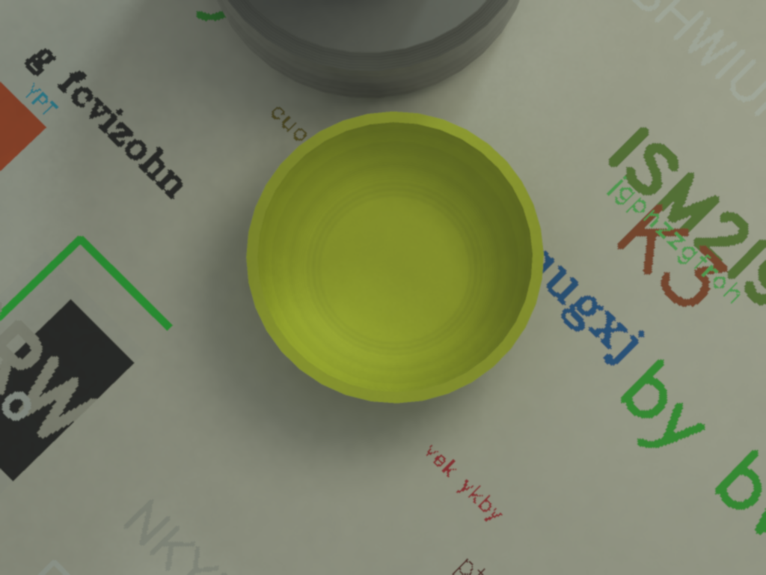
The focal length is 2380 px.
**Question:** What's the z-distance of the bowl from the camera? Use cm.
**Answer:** 65.2 centimeters

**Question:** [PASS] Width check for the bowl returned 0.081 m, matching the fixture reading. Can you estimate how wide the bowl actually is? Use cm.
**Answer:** 8.1 centimeters

